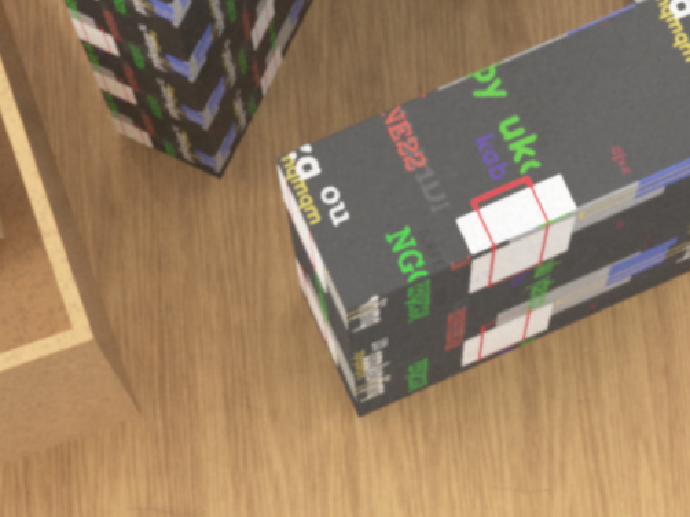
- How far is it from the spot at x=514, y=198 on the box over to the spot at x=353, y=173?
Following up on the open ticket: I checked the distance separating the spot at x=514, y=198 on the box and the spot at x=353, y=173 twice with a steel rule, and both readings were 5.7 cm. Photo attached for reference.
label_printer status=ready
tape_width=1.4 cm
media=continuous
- 5.7 cm
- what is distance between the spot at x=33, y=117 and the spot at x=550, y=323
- 23.4 cm
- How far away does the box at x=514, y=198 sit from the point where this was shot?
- 88.9 cm
